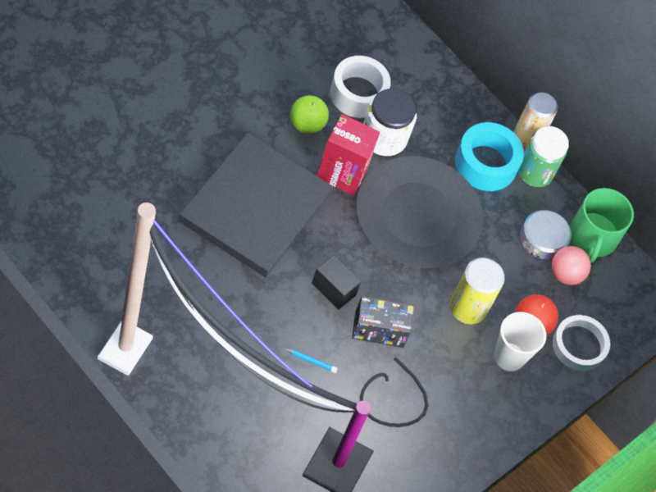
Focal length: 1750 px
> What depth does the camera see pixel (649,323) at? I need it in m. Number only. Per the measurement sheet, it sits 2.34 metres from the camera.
2.34
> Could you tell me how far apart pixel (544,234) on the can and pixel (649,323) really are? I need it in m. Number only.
0.18
